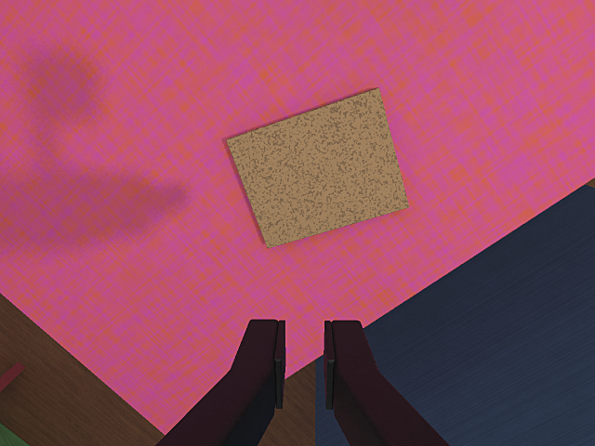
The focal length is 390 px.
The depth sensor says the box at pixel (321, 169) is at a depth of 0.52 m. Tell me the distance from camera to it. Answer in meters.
0.52
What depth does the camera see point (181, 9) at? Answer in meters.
0.49
